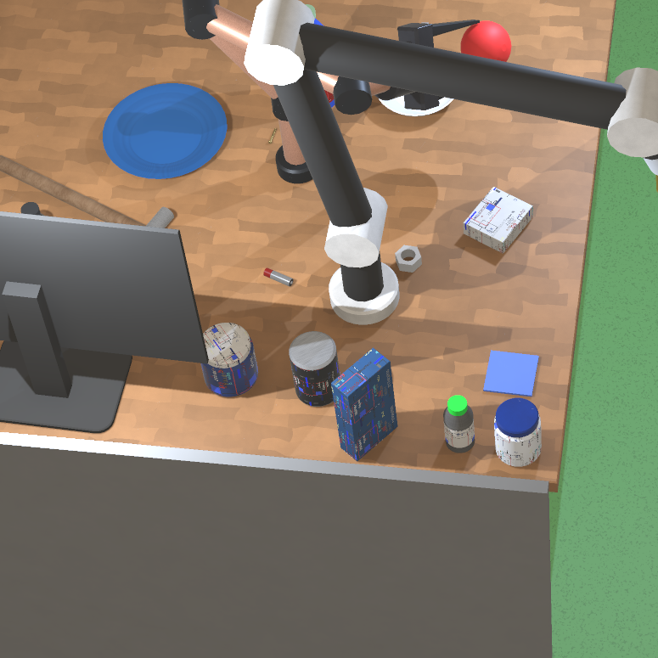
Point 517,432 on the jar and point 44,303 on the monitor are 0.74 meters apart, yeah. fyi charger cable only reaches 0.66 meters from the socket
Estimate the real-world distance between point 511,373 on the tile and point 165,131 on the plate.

0.79 meters

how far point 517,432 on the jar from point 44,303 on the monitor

0.74 meters

